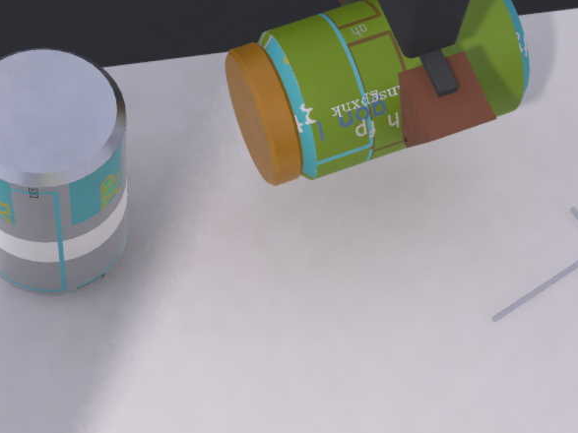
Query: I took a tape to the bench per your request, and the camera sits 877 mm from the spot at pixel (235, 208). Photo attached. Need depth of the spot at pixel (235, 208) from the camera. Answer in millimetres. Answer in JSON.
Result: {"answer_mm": 877}
